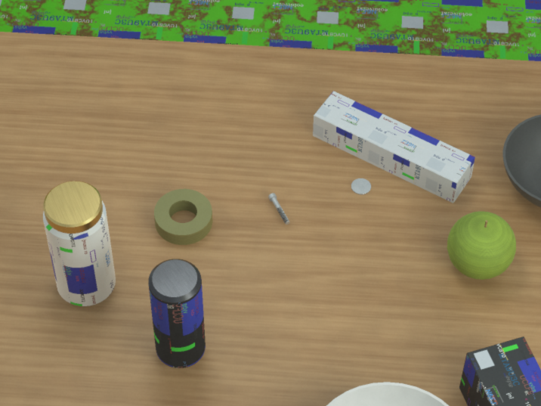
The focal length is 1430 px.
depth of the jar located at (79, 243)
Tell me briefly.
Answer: The jar located at (79, 243) sits about 1.47 m away.
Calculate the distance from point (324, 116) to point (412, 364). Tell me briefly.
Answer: Straight line: 0.33 m.
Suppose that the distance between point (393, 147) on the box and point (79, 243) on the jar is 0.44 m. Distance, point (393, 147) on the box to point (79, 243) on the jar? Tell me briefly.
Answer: I get 0.44 m.
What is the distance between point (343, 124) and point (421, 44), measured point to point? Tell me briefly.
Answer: I get 1.11 m.
